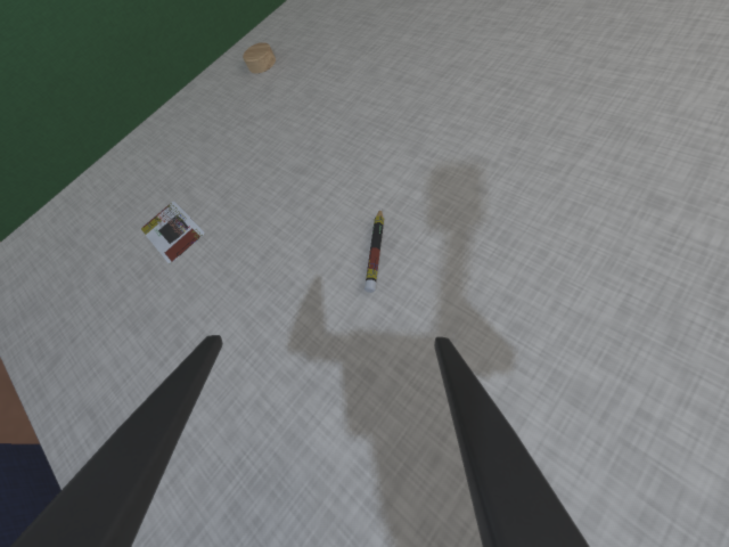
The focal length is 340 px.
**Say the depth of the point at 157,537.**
26.9 centimeters

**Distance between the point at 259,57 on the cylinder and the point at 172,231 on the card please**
30.7 centimeters

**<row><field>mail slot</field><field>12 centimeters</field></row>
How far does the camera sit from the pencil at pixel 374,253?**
33 centimeters

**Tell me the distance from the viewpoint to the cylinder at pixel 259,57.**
52.4 centimeters

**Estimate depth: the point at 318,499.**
25.5 centimeters

